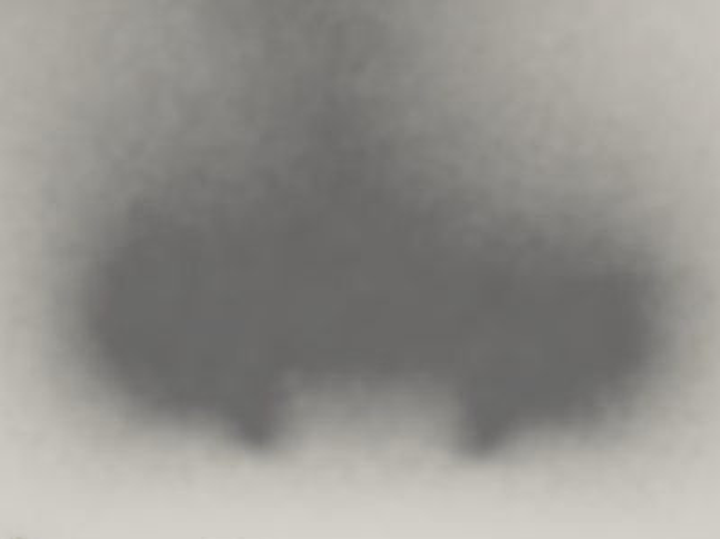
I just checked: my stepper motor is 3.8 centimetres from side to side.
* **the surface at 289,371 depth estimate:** 16.8 centimetres
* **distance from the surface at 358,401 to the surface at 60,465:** 6.2 centimetres
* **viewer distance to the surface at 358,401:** 16.9 centimetres
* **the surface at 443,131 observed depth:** 15.7 centimetres
